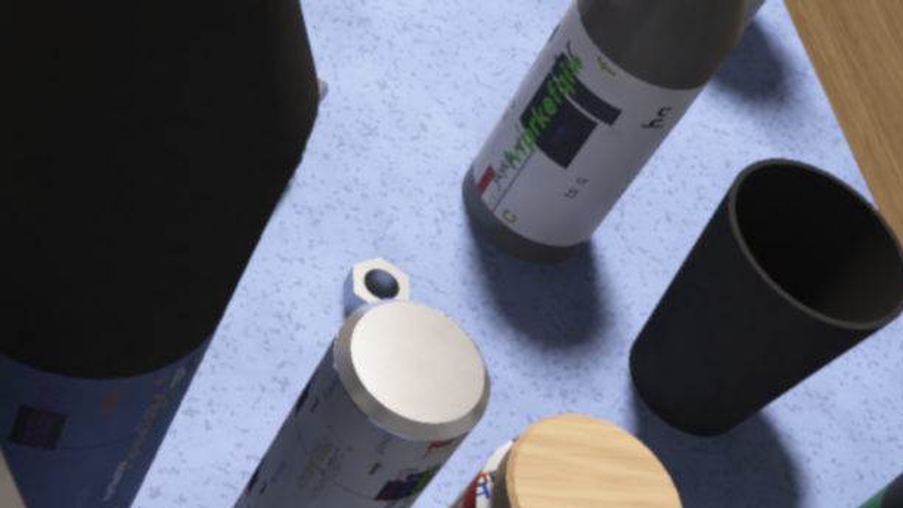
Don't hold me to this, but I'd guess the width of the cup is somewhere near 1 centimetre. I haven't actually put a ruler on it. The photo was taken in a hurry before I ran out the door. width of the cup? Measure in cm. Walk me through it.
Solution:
Distance ≈ 61.6 cm
Opposite edges: (707, 225), (809, 377)
Span in pixels = √((809 − 707)² + (377 − 225)²) = 183 px
Focal length ≈ 1470 px
True span = distance × span in pixels ÷ focal length = 61.6 × 183 ÷ 1470 = 7.7 cm
